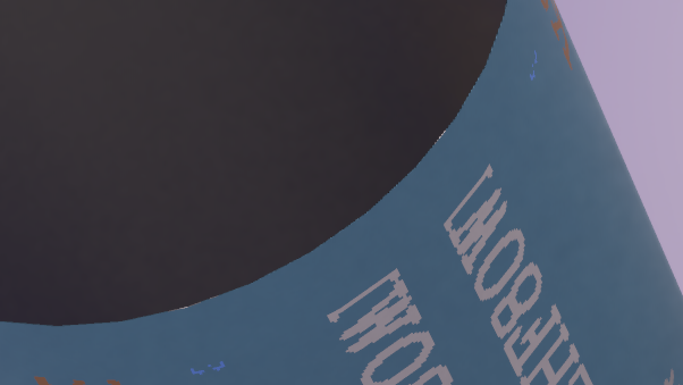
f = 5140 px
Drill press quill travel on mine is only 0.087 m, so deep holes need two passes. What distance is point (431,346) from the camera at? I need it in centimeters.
Seen from the camera, point (431,346) lies at a depth of 59.4 cm.

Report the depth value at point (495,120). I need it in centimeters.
Measured from the camera, point (495,120) is 58.7 cm away.

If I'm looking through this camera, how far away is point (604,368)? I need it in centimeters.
The z-distance from the camera to point (604,368) is 62.2 cm.

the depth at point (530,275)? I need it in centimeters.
The distance between the lens and point (530,275) is 60.2 cm.

